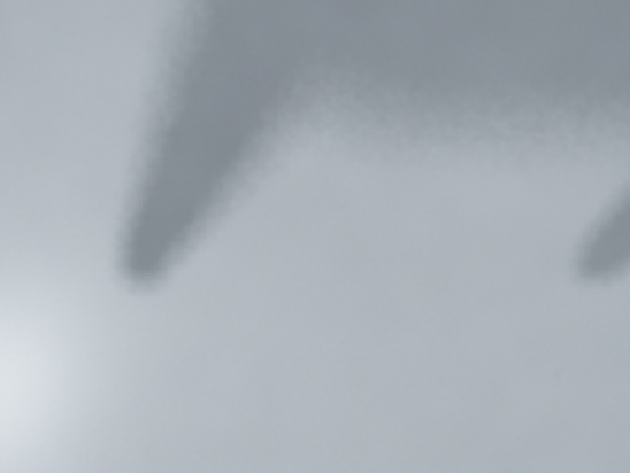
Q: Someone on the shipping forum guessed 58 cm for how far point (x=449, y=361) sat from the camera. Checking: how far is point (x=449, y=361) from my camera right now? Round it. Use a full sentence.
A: Along the camera's viewing axis, point (x=449, y=361) is 14 cm out.
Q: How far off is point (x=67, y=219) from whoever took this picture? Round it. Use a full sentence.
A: In camera coordinates, point (x=67, y=219) has a depth of 12 cm.
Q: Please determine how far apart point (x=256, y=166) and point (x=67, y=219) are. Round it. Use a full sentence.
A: The vector from point (x=256, y=166) to point (x=67, y=219) has a length of 3 cm.
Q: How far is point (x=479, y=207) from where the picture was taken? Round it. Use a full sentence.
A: The distance from the camera to point (x=479, y=207) is 13 cm.
